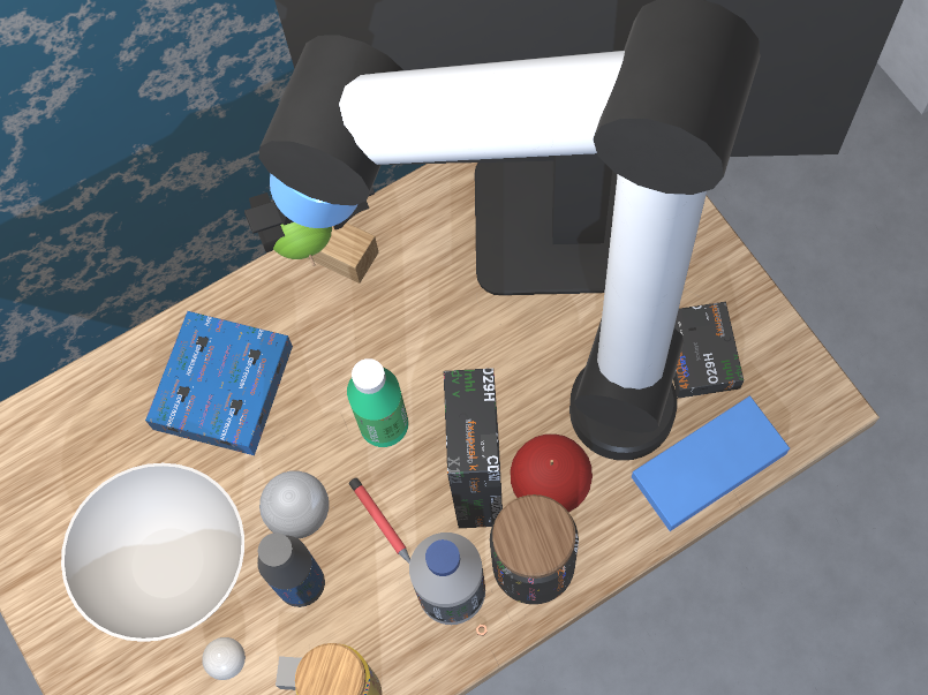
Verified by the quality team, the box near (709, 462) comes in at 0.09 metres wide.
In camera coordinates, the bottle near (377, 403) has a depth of 1.66 metres.
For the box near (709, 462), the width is 0.09 metres.
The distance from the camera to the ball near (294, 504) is 1.68 metres.
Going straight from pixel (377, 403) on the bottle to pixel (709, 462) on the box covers 0.44 metres.
